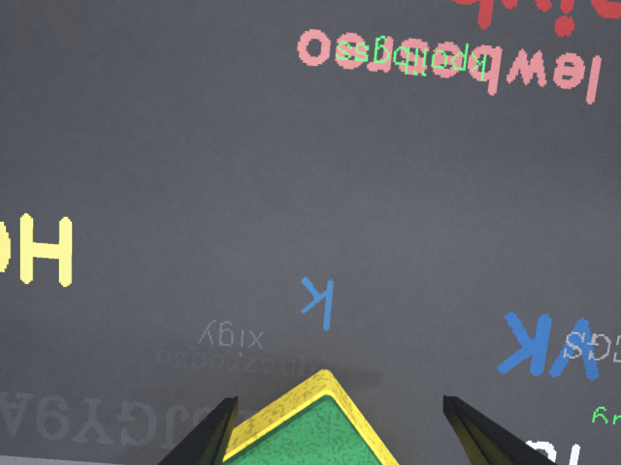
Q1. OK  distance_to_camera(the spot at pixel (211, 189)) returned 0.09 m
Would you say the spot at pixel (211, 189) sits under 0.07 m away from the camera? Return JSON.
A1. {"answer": false}

